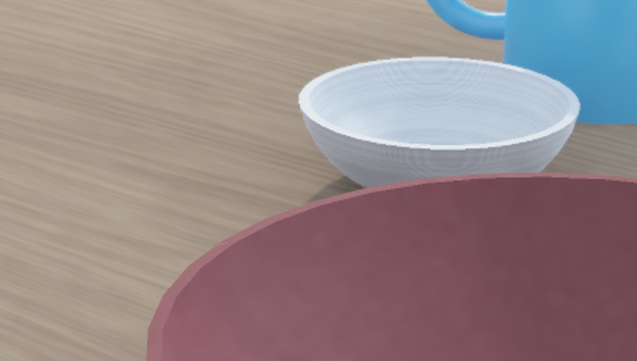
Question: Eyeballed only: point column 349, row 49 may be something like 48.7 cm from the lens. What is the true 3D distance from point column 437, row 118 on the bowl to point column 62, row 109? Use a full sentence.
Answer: Taking depth into account, point column 437, row 118 on the bowl and point column 62, row 109 are 13.3 cm apart.

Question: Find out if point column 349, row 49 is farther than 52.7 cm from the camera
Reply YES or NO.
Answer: YES.

